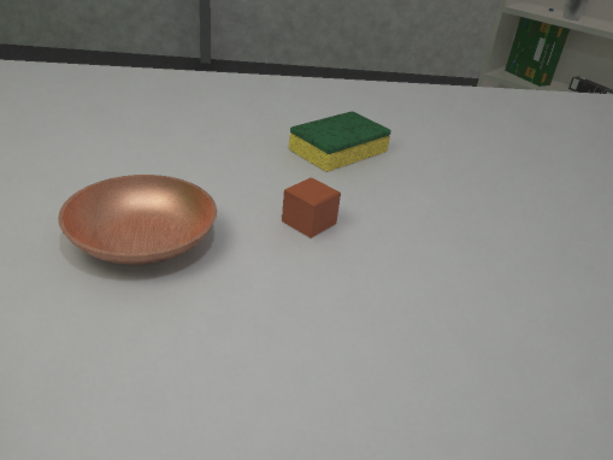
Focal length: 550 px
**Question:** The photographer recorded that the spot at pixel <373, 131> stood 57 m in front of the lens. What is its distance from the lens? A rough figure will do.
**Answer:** It looks closer to 57 cm, so I'd double-check that 57 m.

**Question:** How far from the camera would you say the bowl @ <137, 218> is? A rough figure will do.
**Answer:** 44 cm

